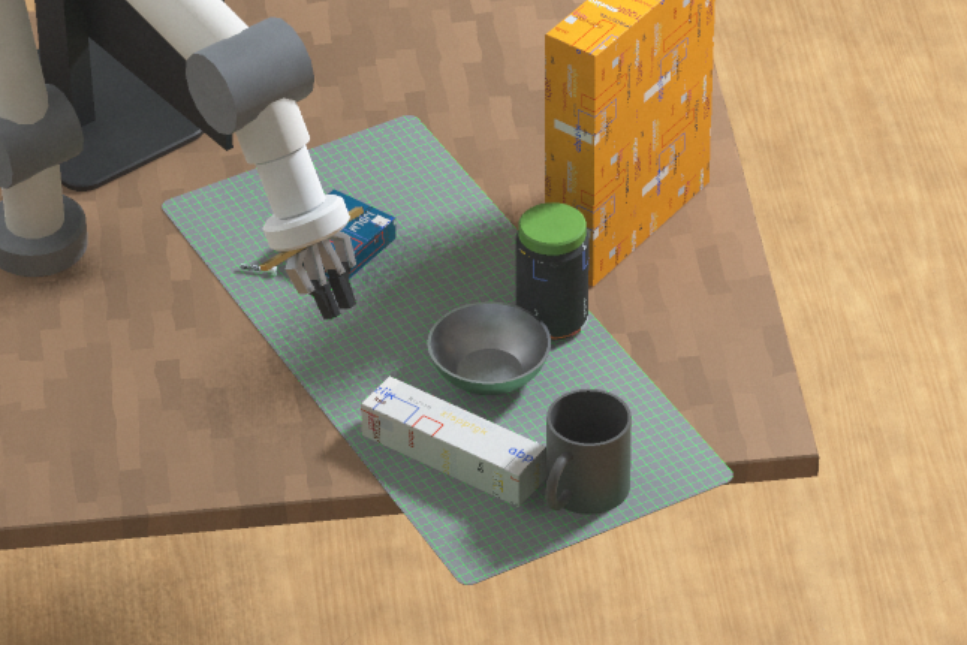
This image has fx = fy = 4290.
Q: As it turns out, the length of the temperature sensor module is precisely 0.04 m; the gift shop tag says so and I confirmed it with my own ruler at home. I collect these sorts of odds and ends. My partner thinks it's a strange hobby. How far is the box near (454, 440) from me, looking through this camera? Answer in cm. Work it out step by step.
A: Physical span ≈ 18.4 cm
Edges: (365, 400), (542, 481)
Span in the image = sqrt((542 - 365)^2 + (481 - 400)^2) = 195 px
Distance = focal length * physical span / span in the image = 4290 * 18.4 / 195 = 404.8 cm
